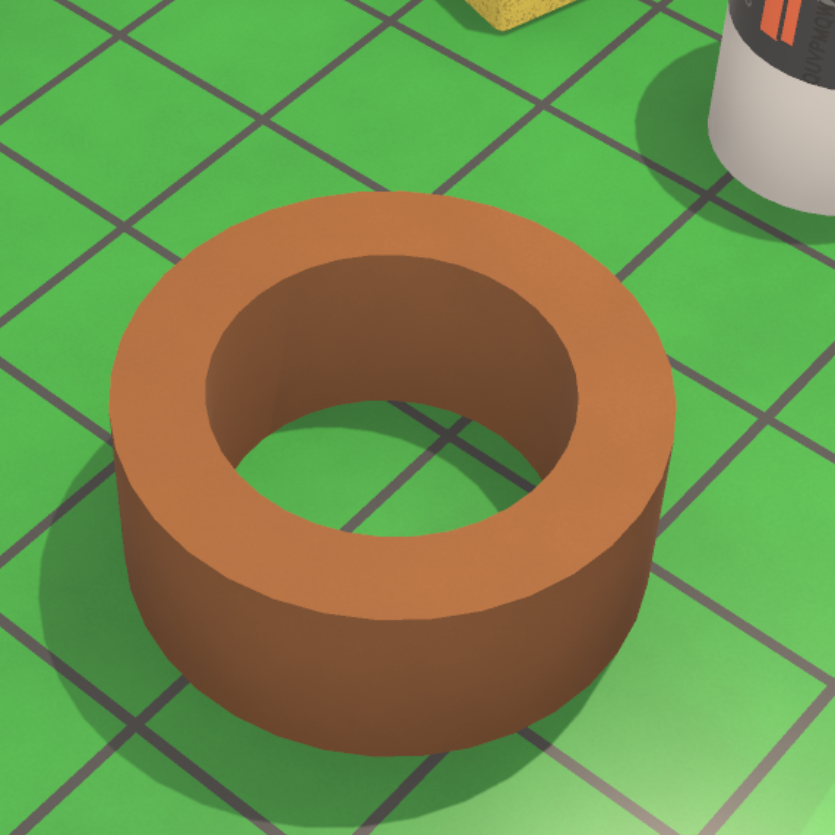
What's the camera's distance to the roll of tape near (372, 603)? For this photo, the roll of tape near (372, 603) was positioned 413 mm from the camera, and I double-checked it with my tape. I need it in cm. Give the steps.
Depth ≈ 41.3 cm (as stated)
So the depth is 41.3 cm.
